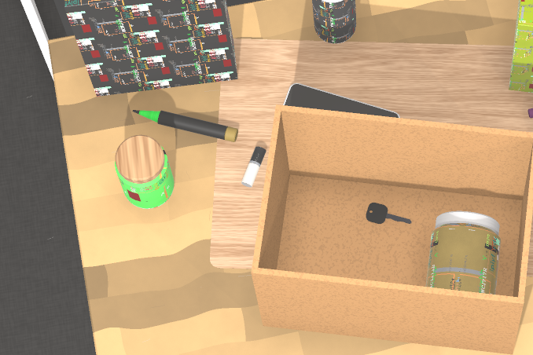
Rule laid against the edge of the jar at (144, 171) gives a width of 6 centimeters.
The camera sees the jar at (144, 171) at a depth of 241 centimeters.
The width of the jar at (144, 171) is 6 centimeters.
